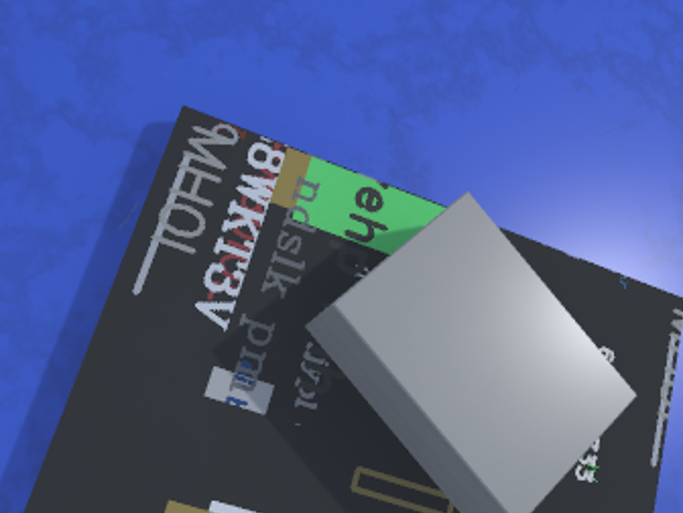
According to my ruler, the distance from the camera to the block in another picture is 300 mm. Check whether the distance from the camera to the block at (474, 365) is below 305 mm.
Yes
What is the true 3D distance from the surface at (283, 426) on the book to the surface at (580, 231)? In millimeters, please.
Roughly 126 mm
